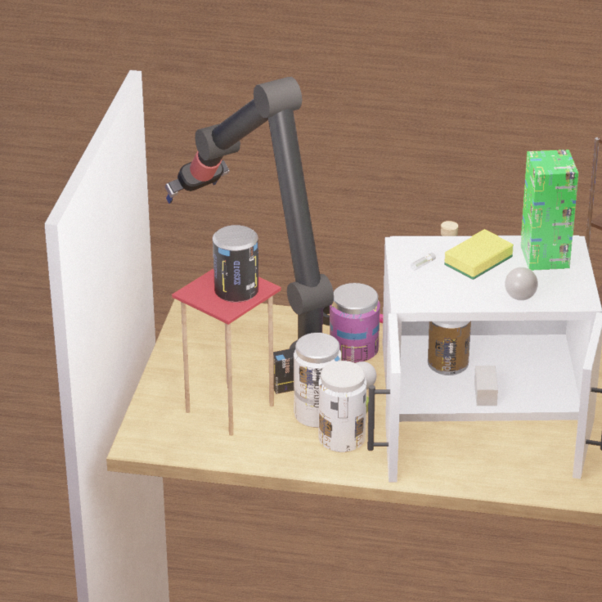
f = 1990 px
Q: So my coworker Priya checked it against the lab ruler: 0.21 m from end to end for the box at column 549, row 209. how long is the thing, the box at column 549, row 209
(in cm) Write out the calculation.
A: Real size = 21.0 cm (from the question)
There's nothing to calculate: the length is 21.0 cm.
